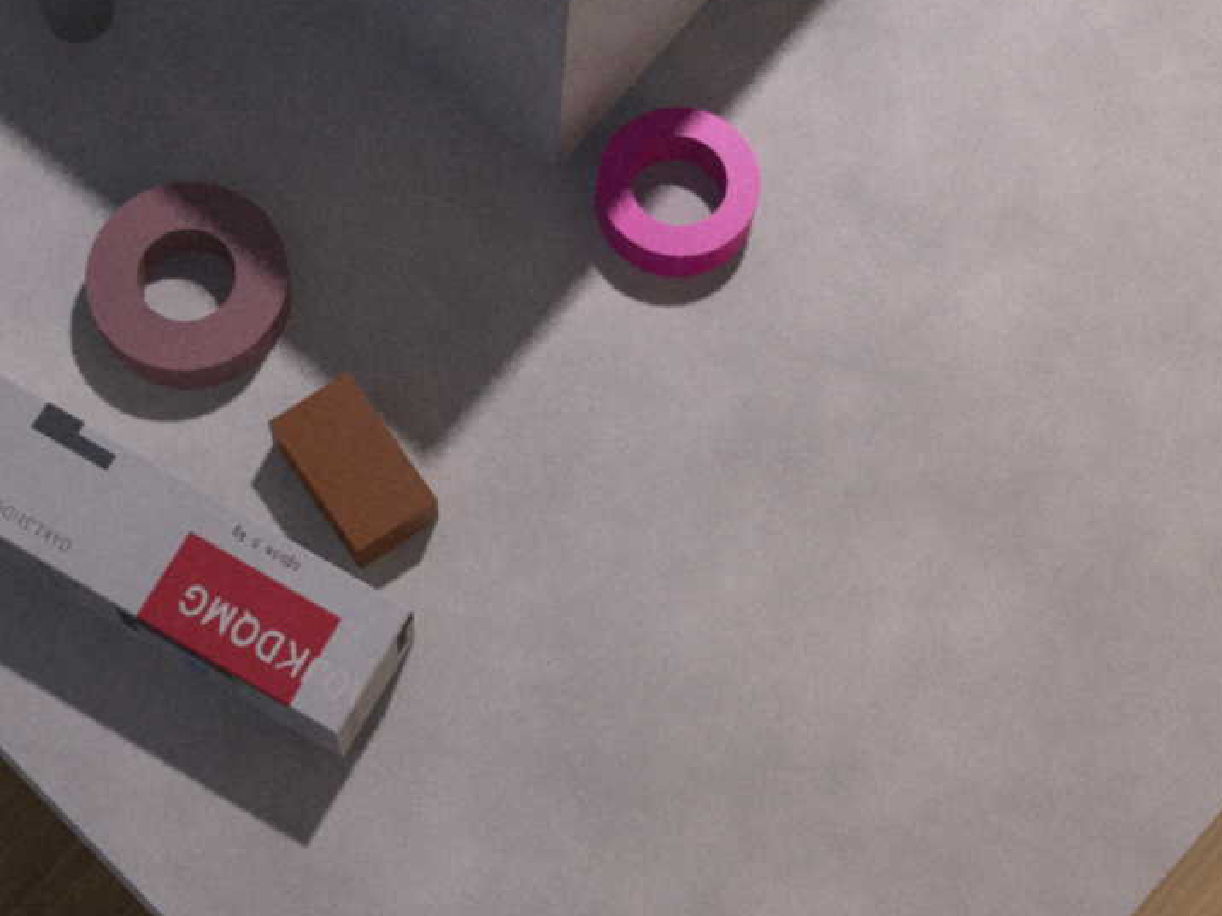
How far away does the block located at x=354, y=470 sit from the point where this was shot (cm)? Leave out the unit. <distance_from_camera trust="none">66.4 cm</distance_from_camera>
76.8
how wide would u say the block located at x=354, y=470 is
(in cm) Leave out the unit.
3.1
